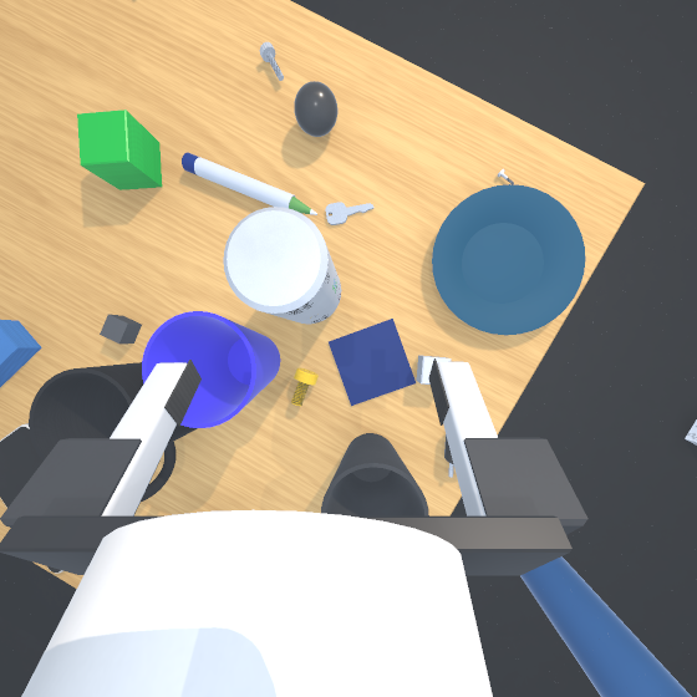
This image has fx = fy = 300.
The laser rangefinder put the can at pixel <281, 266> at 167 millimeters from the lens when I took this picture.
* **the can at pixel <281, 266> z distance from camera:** 167 millimeters
